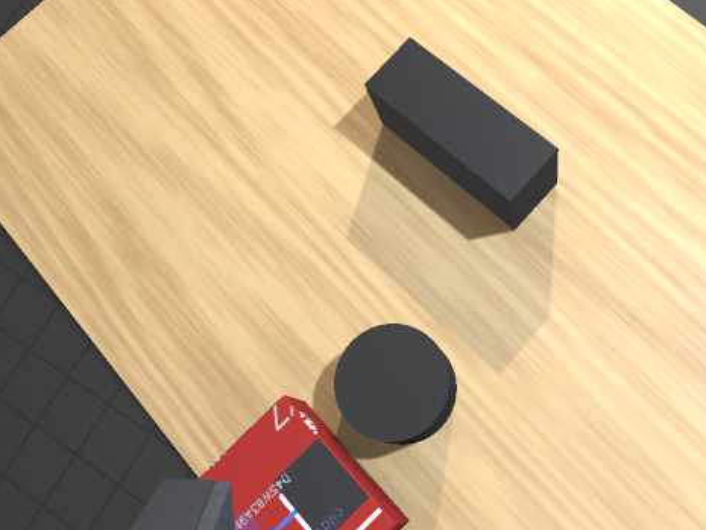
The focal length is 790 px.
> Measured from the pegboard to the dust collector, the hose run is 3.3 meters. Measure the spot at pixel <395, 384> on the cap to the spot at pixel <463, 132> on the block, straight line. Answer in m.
0.113
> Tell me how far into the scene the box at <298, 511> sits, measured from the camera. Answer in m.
0.326
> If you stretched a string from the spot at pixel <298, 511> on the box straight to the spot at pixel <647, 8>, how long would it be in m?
0.289
